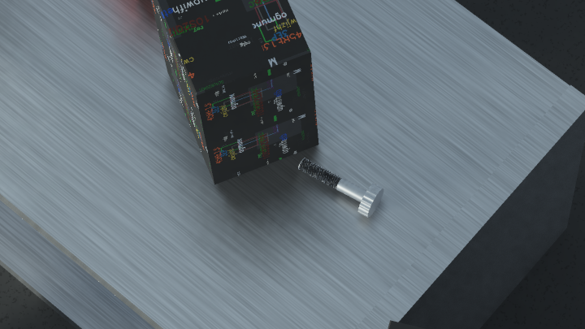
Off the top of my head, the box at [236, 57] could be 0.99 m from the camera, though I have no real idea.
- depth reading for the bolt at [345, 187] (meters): 1.24
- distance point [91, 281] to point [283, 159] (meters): 0.24
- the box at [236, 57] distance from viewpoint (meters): 1.15
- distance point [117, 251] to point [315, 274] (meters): 0.11
